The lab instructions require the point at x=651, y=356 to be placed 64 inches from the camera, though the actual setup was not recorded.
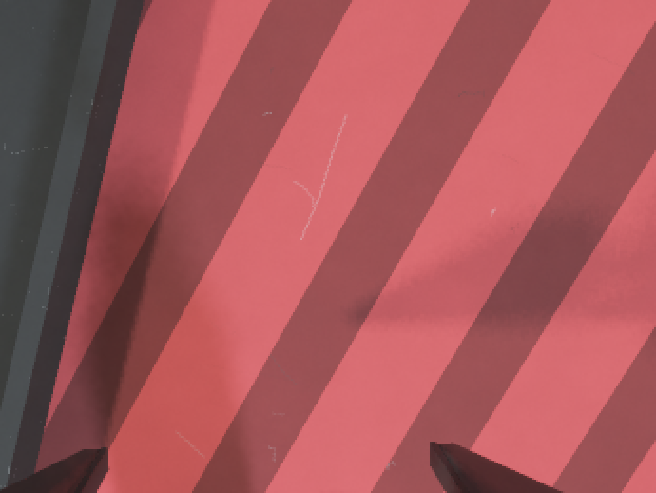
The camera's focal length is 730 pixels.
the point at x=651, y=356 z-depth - 10.8 inches
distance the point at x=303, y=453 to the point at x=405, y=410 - 1.6 inches
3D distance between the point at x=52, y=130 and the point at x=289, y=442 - 5.5 inches
